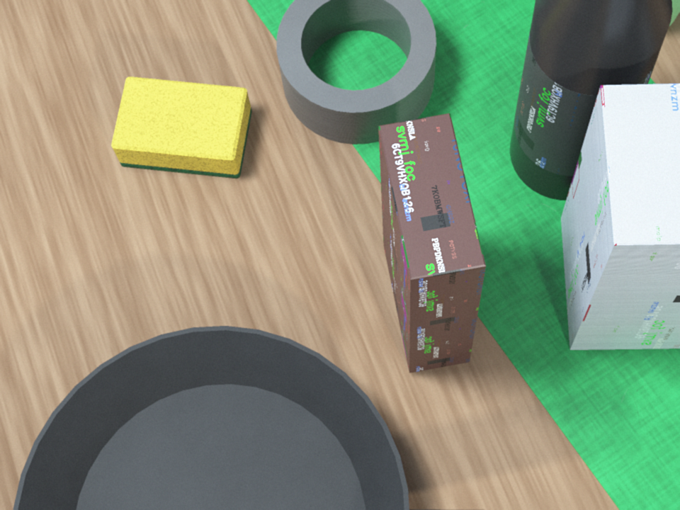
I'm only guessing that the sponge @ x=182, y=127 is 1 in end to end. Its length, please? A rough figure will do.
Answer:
4 in.
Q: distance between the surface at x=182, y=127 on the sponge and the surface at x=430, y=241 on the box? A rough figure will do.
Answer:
10 in.
